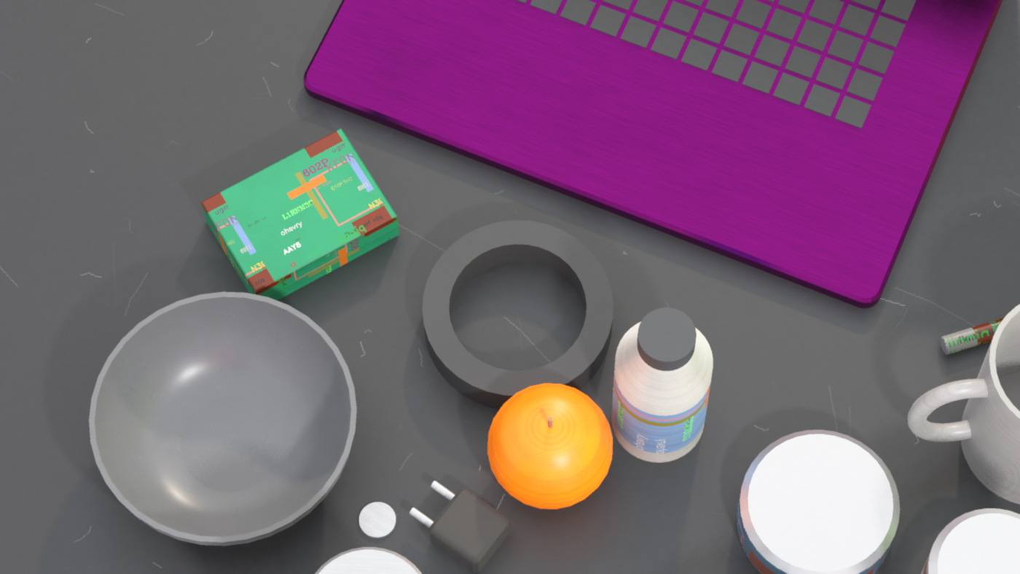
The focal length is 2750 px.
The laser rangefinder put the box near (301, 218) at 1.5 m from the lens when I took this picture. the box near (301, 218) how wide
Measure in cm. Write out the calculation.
Depth = 150.0 cm, as given
Endpoints: (228, 257), (373, 179)
Size in the image = sqrt((373 - 228)^2 + (257 - 179)^2) = 165 px
True size = depth * size in the image / focal length = 150.0 * 165 / 2750 = 9.0 cm
